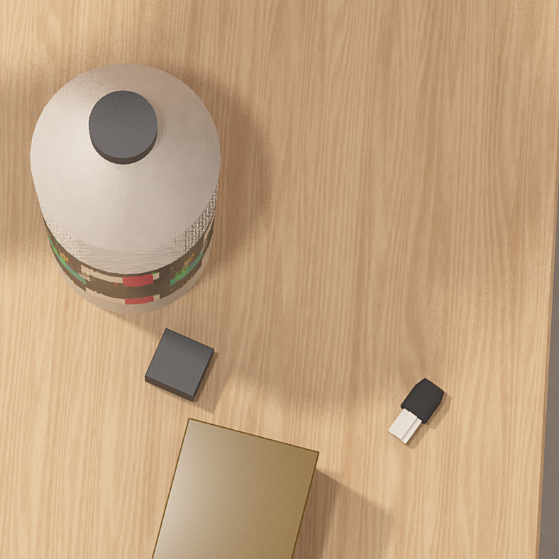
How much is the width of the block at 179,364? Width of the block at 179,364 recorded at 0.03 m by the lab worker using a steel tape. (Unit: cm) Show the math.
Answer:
Physical size = 3.0 cm, as given
Answer: 3.0 cm
